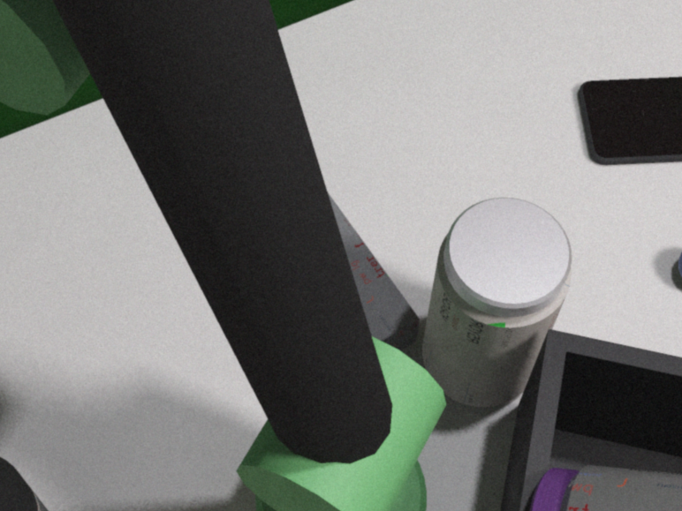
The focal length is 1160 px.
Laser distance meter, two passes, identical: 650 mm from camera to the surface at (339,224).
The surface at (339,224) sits 650 mm from the camera.
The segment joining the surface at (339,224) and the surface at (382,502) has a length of 208 mm.
